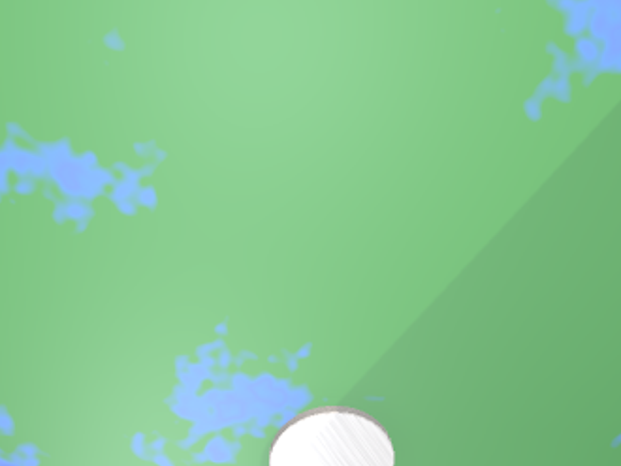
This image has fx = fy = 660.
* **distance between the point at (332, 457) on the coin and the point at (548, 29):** 70 millimetres
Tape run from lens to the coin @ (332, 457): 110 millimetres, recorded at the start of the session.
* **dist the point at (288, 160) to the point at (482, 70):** 28 millimetres
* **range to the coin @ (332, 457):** 110 millimetres
